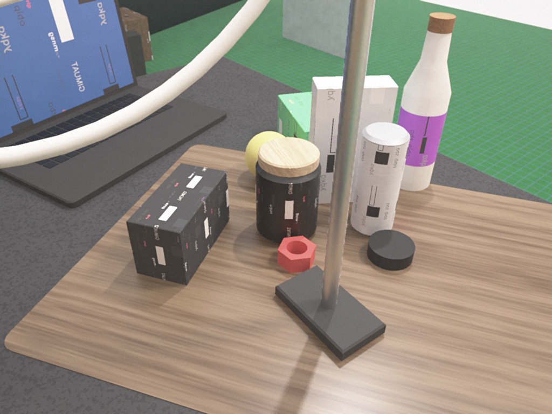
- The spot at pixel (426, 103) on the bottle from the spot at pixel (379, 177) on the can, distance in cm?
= 13.7
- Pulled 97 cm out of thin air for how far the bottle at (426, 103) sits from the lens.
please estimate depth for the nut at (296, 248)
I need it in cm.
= 55.8
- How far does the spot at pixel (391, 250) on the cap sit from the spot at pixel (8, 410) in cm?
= 40.3
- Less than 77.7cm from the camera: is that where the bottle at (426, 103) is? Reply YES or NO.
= YES
